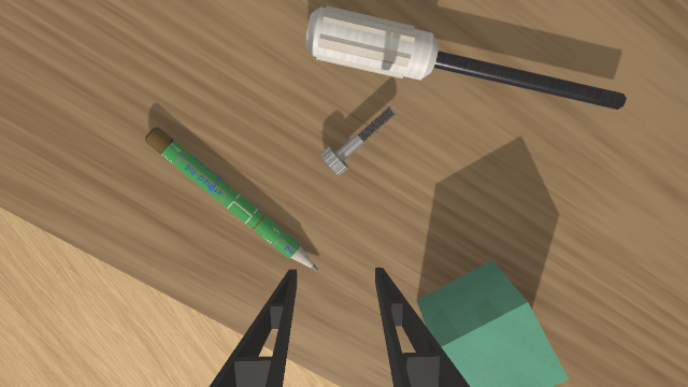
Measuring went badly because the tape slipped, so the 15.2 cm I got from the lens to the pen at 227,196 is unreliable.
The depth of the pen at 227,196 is 18.7 cm.
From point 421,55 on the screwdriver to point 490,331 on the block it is 10.6 cm.
